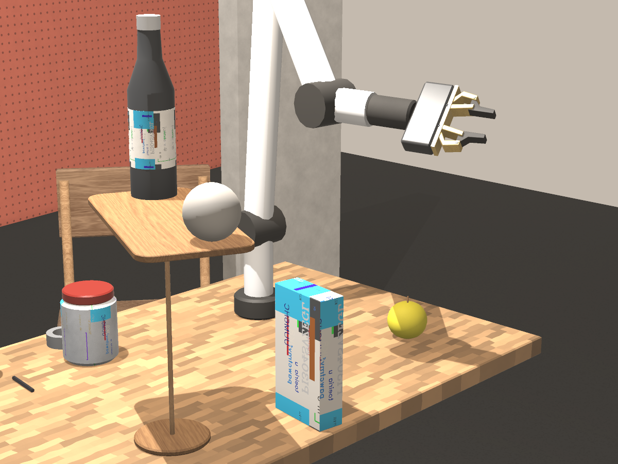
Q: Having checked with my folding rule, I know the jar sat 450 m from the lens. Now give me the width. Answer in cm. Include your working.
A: 450 m can't be right, so I'll go by the picture.
Distance ≈ 176.4 cm
Edges: (61, 324), (117, 322)
Size in pixels = √((117 - 61)² + (324 - 322)²) = 56 px
Focal length ≈ 1200 px
Physical size = distance · size in pixels / focal length = 176.4 · 56 / 1200 = 8.2 cm
